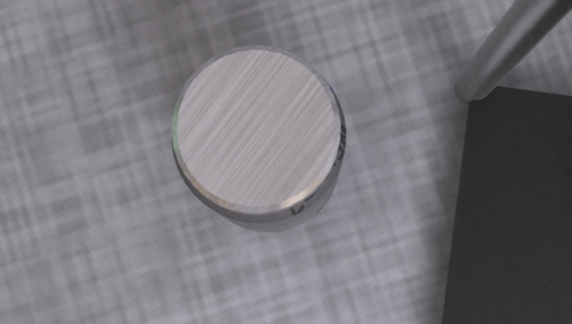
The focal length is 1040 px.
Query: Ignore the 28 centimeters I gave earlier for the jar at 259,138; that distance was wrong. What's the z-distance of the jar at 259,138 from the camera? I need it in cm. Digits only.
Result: 34
